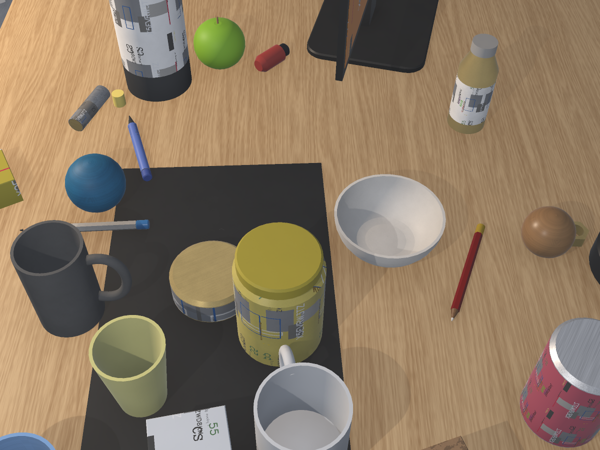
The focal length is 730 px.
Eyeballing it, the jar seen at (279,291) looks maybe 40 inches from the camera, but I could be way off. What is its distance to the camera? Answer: It's roughly 24.2 inches from the lens.
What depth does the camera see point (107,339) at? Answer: Around 25.4 inches.
